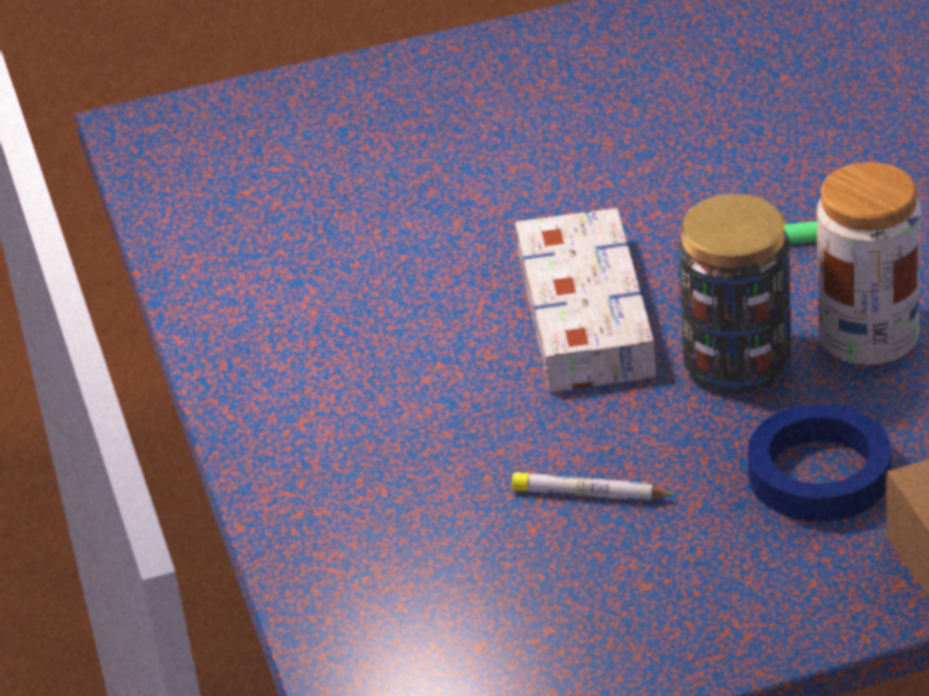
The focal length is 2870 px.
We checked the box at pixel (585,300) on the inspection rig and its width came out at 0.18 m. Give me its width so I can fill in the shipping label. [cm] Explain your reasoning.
True span ≈ 18.0 cm (from the question)
So the width is 18.0 cm.
